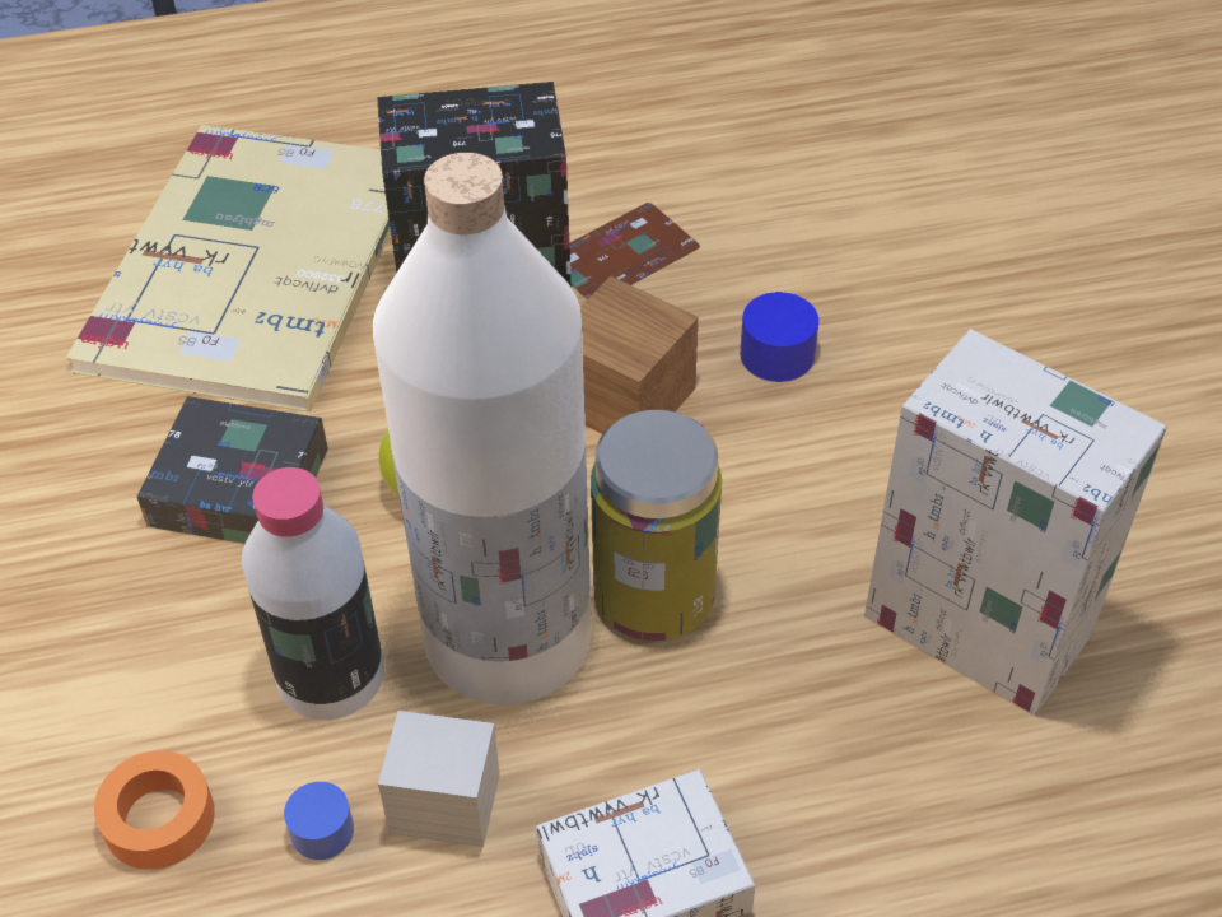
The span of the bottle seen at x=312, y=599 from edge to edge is 0.053 m.
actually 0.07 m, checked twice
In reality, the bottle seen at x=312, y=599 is 0.07 m wide.
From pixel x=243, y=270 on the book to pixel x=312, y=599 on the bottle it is 0.446 m.
